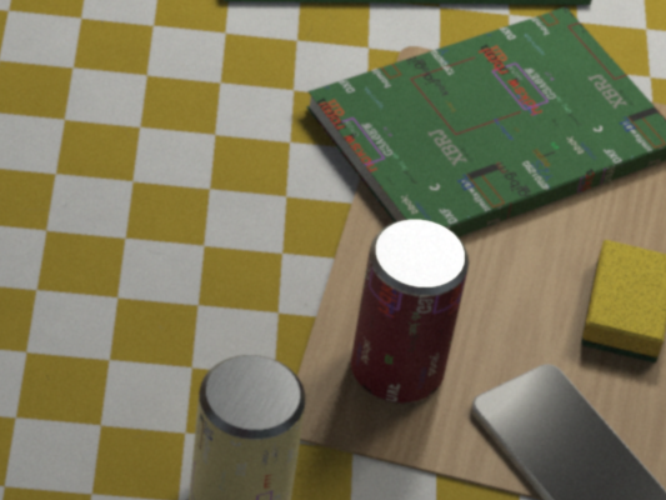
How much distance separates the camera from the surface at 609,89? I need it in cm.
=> About 178 cm.
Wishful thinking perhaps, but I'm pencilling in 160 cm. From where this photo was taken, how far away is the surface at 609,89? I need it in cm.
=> About 178 cm.
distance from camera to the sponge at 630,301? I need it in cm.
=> About 162 cm.
